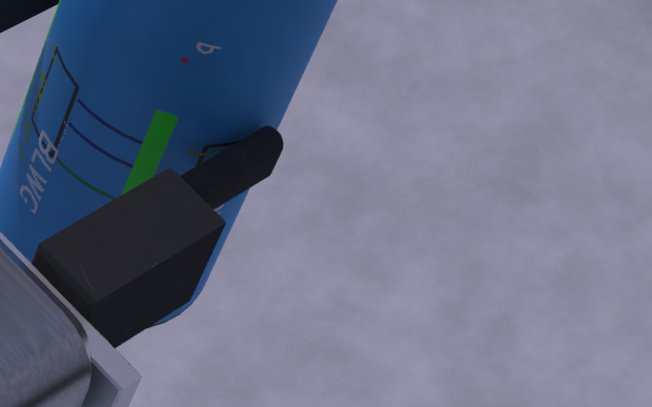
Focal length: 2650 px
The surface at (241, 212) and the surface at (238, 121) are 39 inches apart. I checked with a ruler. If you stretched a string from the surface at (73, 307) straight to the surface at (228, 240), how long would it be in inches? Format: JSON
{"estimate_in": 40}
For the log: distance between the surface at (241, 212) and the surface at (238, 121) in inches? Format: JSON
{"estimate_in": 39}
